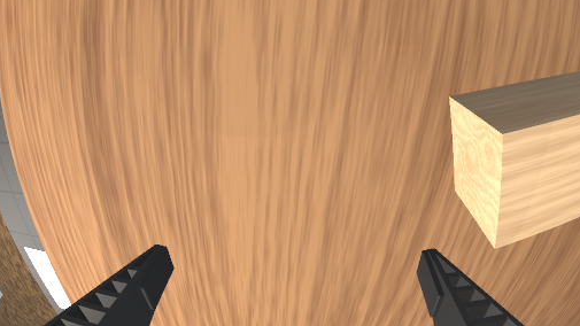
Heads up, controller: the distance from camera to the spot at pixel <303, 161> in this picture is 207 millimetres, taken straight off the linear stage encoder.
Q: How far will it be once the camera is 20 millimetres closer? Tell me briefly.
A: That would be 187 millimetres.
